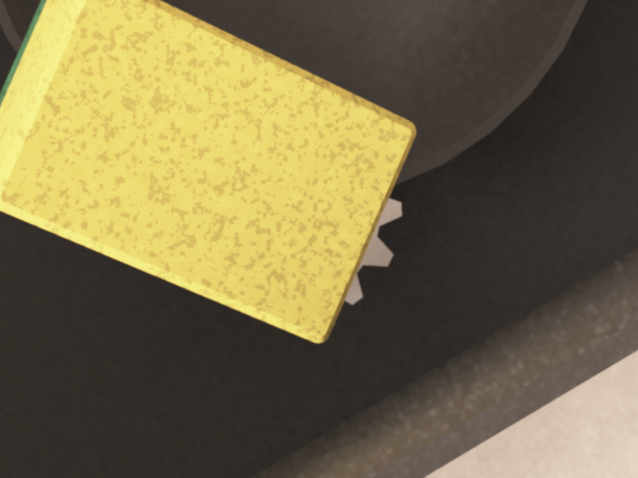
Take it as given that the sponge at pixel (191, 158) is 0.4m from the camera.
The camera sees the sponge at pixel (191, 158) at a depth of 0.4m.
